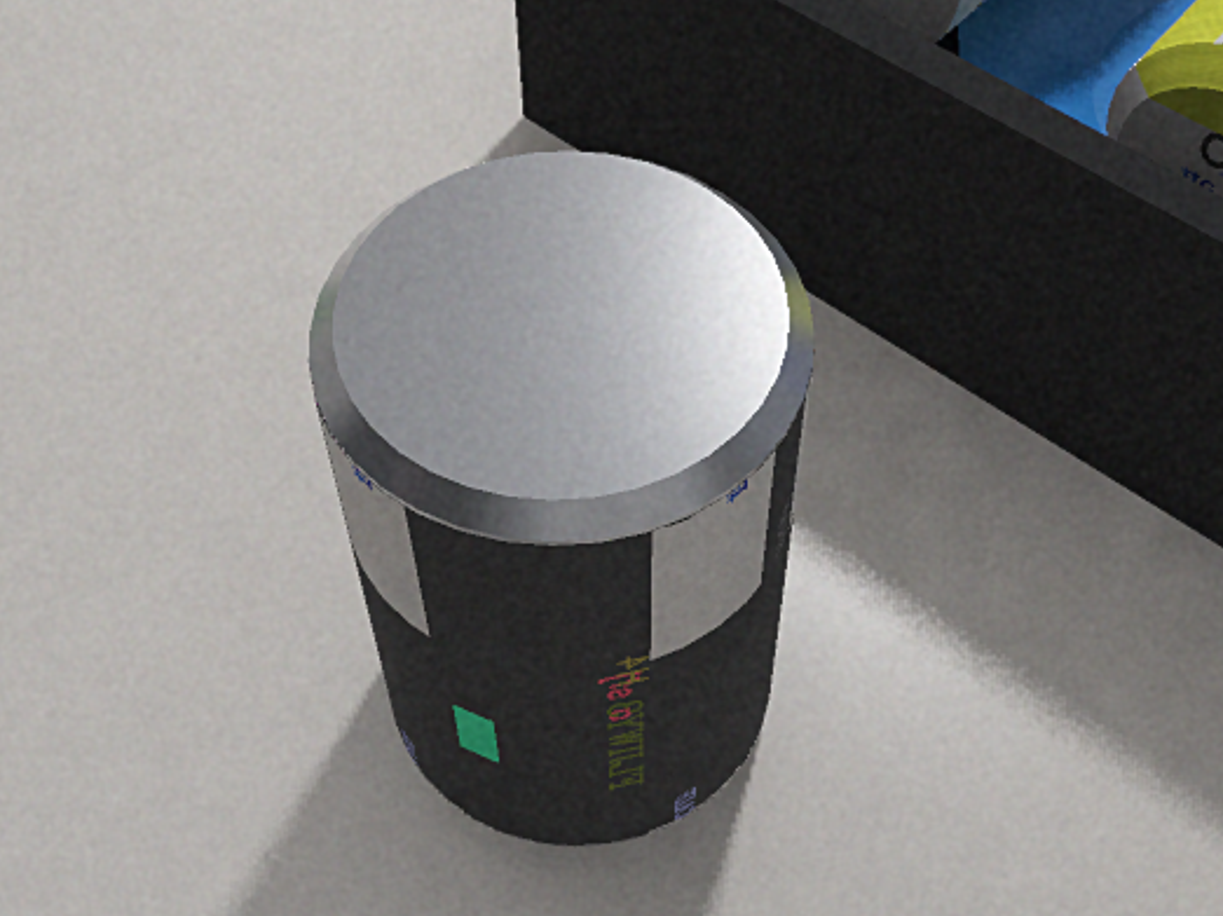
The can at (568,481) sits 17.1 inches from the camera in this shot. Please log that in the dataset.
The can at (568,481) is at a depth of 17.1 inches.
